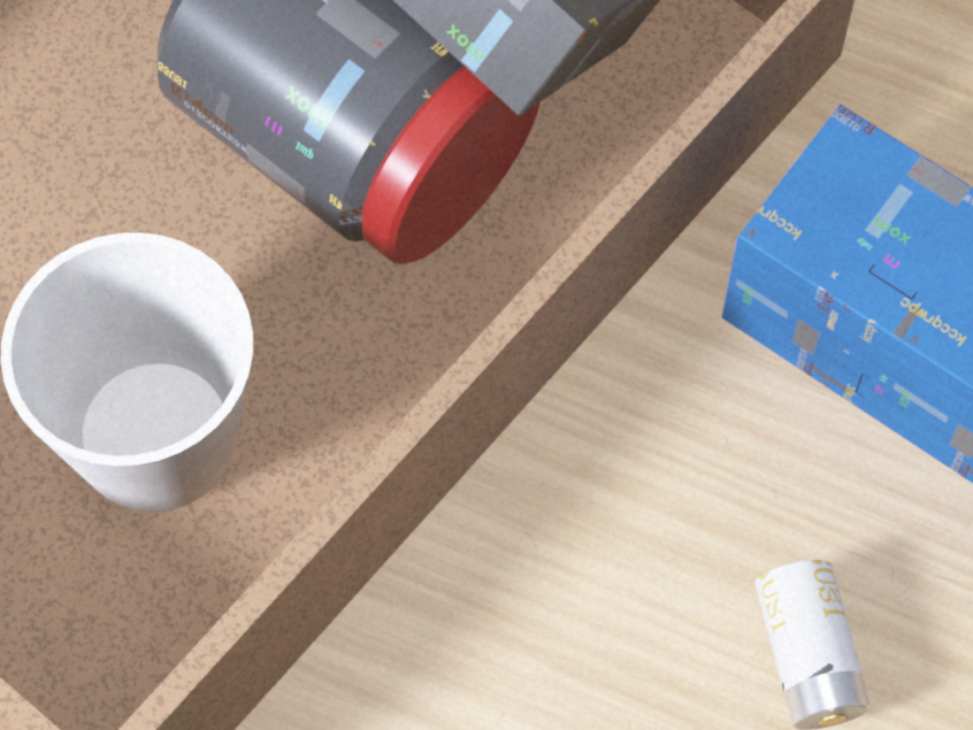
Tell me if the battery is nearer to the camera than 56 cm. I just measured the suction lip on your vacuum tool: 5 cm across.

No

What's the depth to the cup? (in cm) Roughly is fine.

92 cm

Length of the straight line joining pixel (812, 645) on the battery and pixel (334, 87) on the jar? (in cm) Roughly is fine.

24 cm

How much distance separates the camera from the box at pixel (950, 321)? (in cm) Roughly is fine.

85 cm

